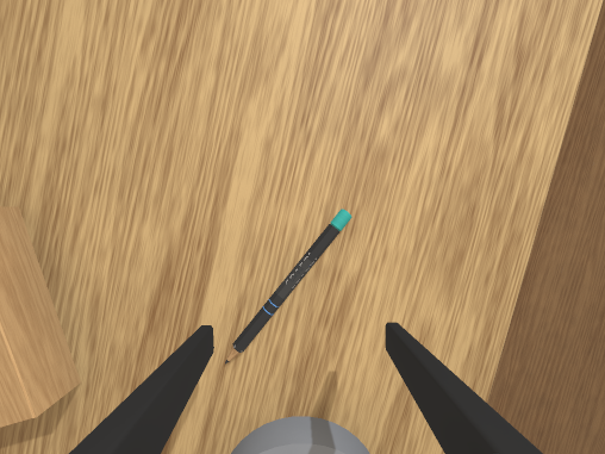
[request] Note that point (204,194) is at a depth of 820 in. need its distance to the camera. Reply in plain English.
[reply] I think there's been a mix-up: it looks like 7.4 in, not 820 in.
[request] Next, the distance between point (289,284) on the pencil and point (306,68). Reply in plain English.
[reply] Roughly 5.5 in.
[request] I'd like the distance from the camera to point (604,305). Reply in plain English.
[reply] Somewhere near 37.5 in.
